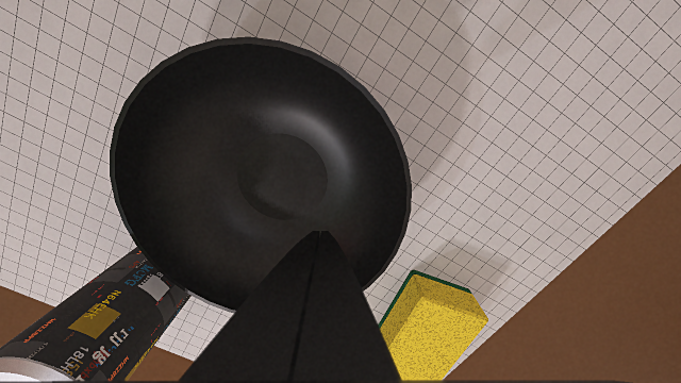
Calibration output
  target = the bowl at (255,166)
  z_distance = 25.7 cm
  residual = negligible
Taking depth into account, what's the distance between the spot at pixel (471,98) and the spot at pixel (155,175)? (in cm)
28.7 cm.
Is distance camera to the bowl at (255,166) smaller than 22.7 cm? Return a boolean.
False
